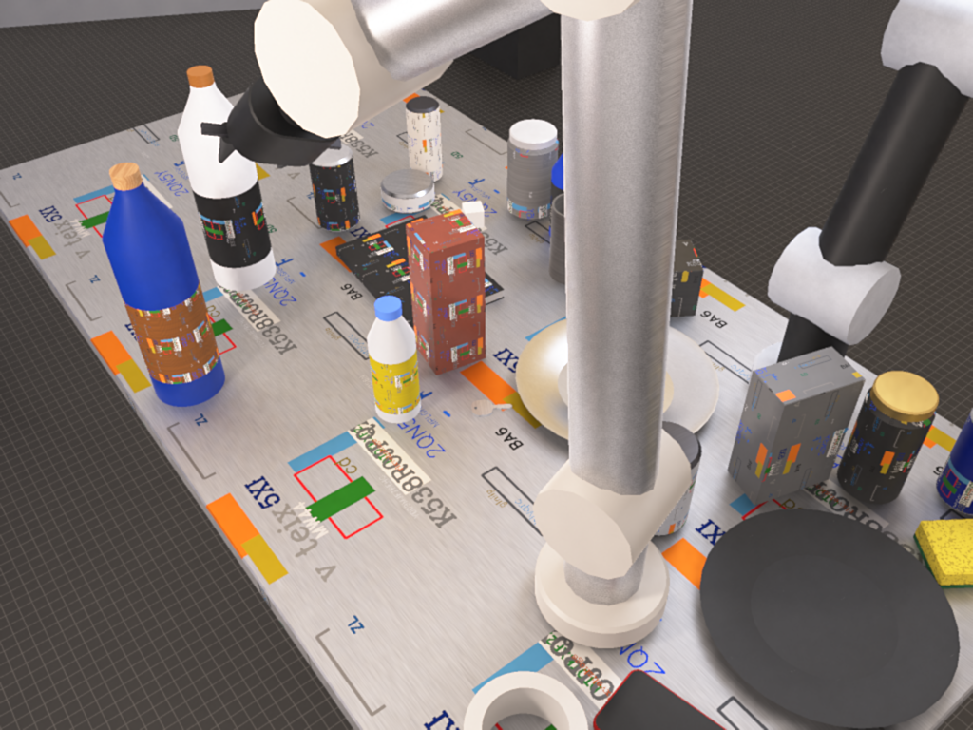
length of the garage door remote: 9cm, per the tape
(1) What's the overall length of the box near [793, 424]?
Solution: 18cm.
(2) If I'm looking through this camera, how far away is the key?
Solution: 114cm.
